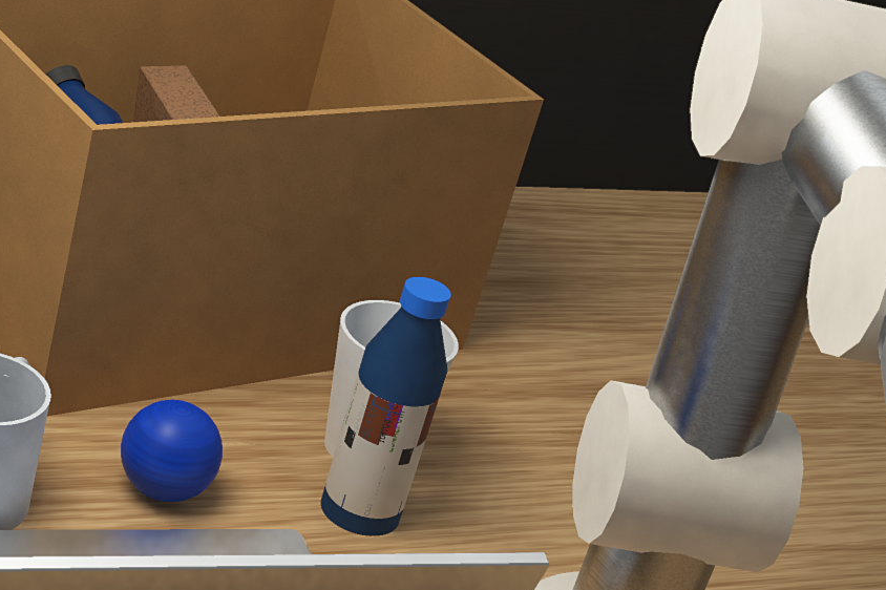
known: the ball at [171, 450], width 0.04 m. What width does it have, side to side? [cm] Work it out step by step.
Physical size ~ 4.0 cm (given)
There's nothing to calculate: the width is 4.0 cm.
